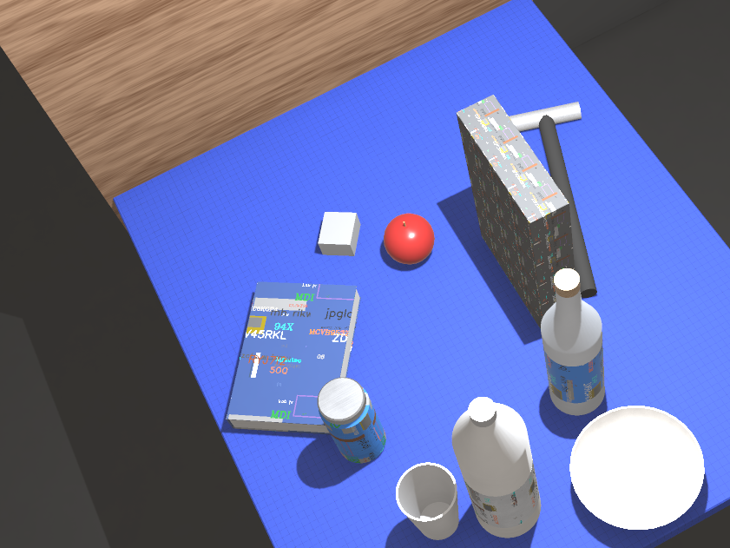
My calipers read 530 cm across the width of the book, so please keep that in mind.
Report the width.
Roughly 16 cm. The 530 cm figure must have the wrong number or unit.

